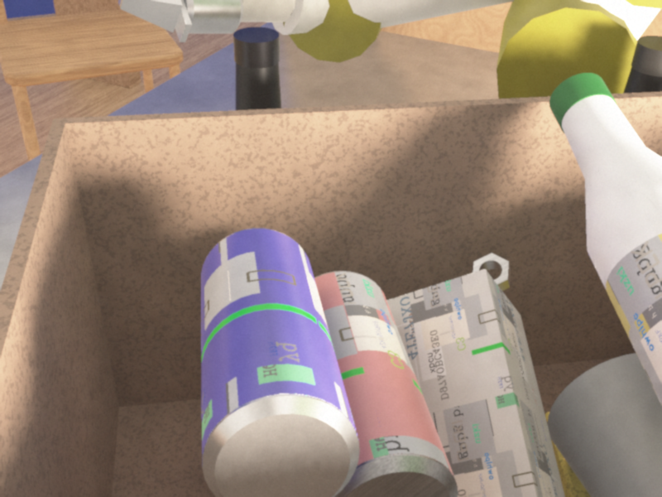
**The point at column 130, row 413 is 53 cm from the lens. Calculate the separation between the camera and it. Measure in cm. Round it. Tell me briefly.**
It's 53 cm.

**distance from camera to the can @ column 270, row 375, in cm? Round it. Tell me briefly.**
The camera is 25 cm from the can @ column 270, row 375.

